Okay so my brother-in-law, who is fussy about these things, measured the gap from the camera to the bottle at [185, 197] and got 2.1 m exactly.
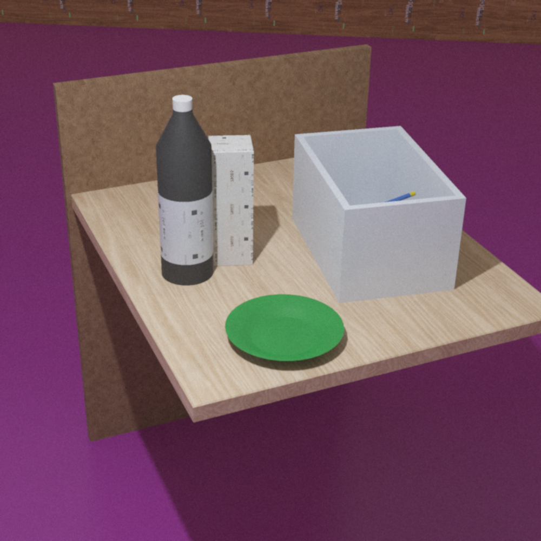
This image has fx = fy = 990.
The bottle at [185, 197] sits 2.1 m from the camera.
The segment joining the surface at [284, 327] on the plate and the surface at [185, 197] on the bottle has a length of 0.3 m.
